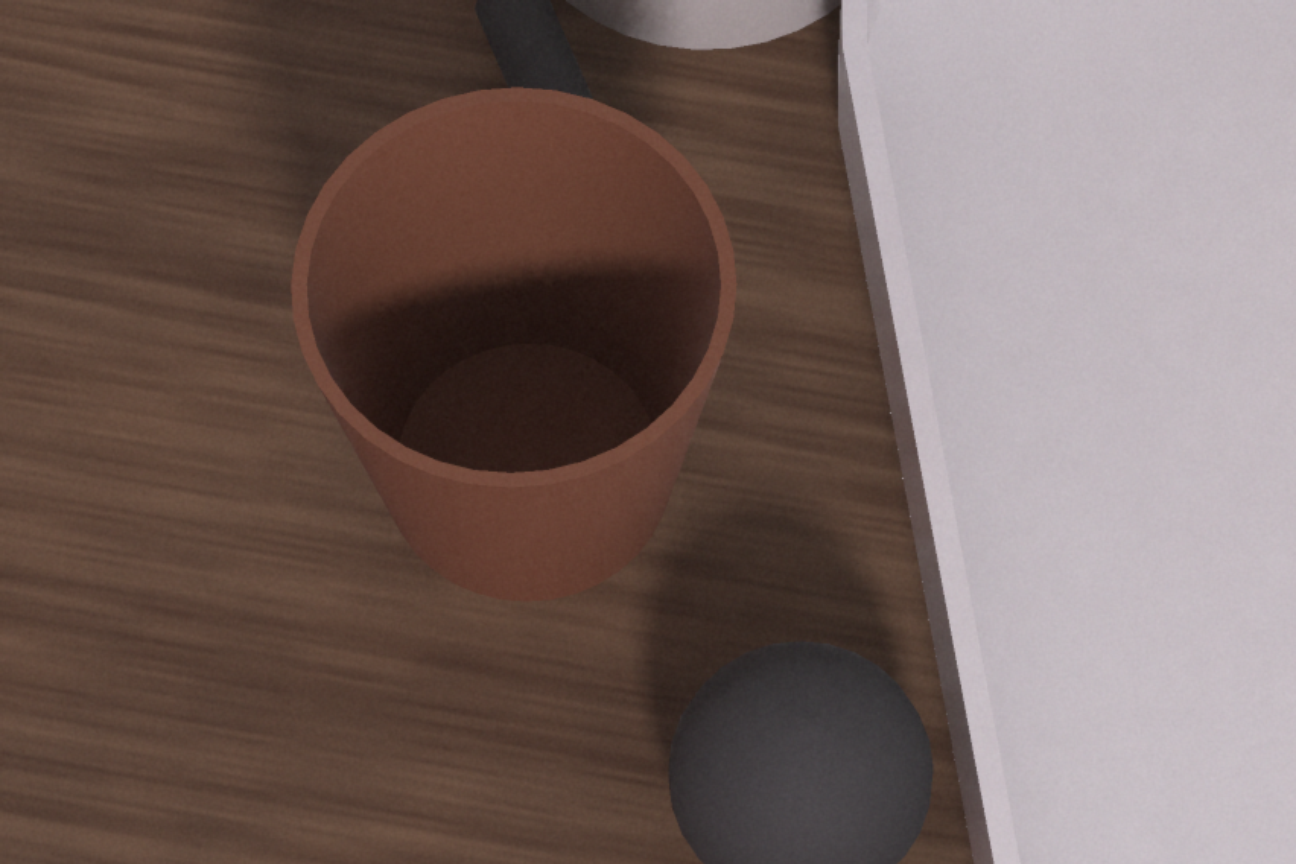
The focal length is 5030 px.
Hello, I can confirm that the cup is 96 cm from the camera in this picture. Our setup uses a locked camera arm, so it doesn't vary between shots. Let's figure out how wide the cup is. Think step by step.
Distance from the camera ≈ 96.0 cm (given)
Edge pixels: (296, 257), (701, 408)
Size in the image = √((701 - 296)² + (408 - 257)²) = 432 px
True size = distance from the camera × size in the image / focal length = 96.0 × 432 / 5030 = 8.2 cm
